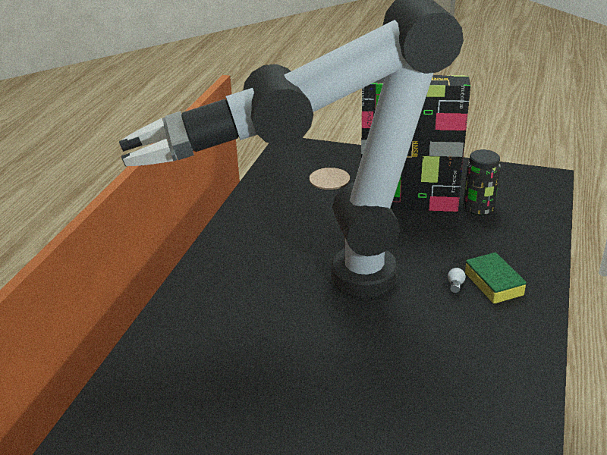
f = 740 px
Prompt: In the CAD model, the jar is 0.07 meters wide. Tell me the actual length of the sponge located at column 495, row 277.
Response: 0.12 meters.

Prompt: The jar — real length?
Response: 0.15 meters.

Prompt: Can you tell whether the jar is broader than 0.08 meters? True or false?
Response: False.

